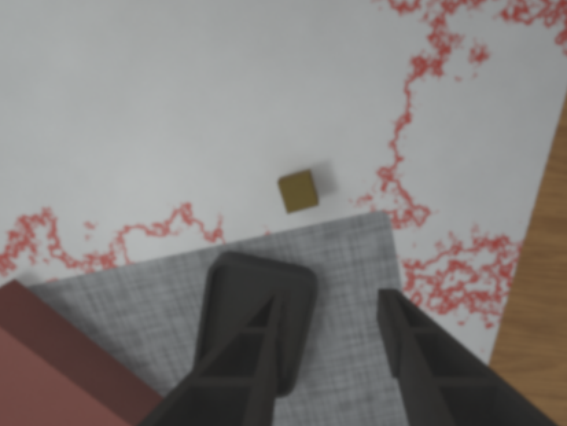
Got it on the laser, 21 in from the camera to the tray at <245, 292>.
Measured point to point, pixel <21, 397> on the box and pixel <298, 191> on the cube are 17 in apart.
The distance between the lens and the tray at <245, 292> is 21 in.
